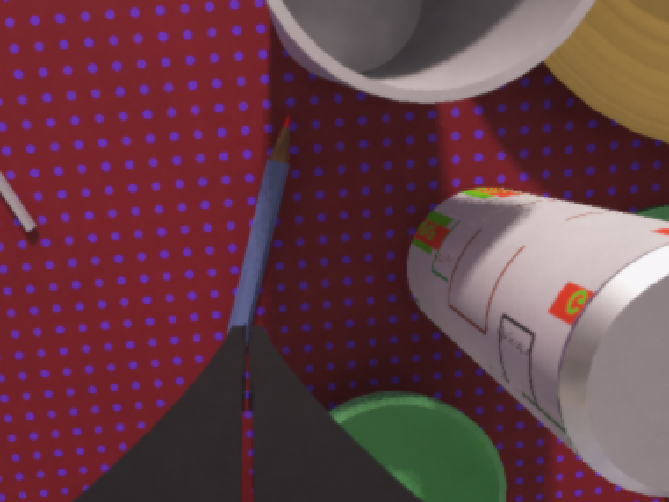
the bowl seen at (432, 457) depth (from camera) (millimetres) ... 270
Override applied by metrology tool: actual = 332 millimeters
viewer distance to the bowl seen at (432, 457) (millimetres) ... 332
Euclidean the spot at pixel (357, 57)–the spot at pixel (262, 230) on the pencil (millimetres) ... 98
